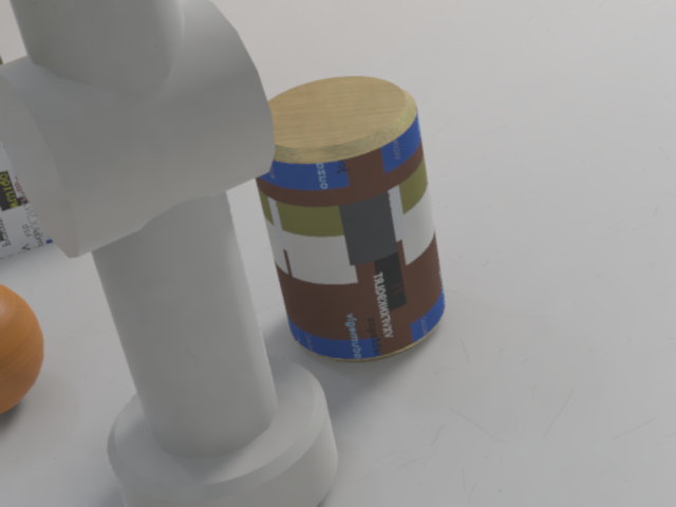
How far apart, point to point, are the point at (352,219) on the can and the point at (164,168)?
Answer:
133 millimetres.
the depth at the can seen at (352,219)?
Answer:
502 millimetres.
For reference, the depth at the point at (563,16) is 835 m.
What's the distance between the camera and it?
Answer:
That 835 m doesn't fit this picture. I'd estimate 835 millimetres.
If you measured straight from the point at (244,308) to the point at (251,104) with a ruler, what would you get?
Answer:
83 millimetres.
